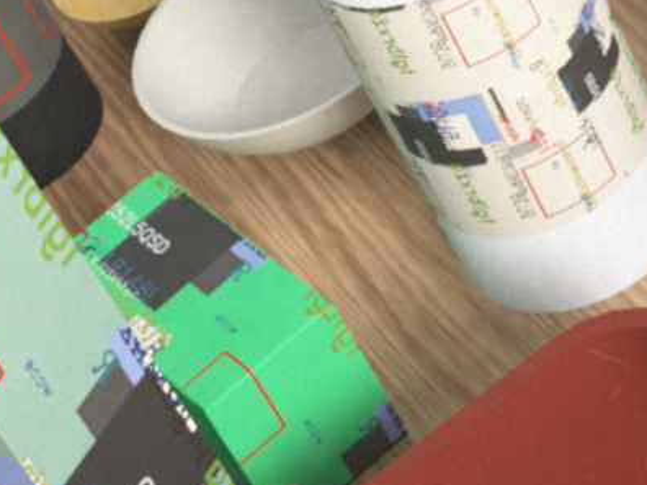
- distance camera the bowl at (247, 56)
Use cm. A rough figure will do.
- 130 cm
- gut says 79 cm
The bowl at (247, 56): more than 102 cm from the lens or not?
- yes
